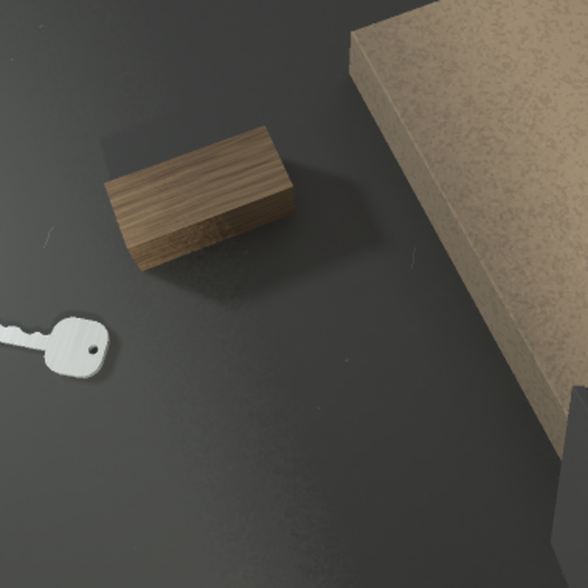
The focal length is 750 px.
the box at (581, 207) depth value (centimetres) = 28.8
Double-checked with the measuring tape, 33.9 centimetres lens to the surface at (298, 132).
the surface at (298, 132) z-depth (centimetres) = 33.9
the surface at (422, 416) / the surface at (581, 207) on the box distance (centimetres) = 10.3
